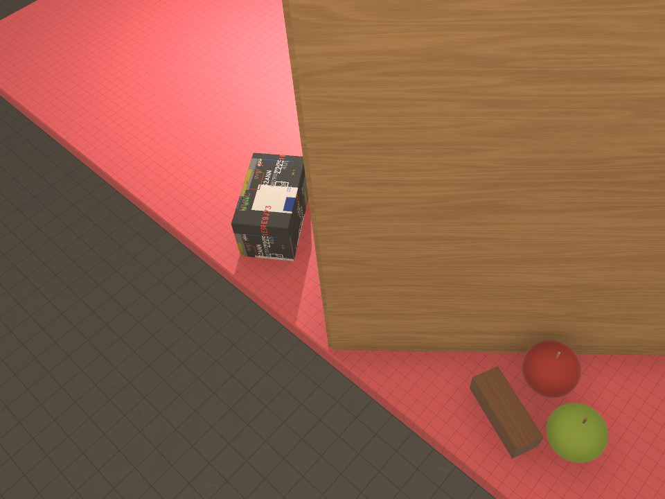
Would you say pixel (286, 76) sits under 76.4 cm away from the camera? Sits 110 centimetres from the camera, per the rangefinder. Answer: No
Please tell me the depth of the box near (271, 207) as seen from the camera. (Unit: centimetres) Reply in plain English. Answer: The depth of the box near (271, 207) is 83.7 cm.
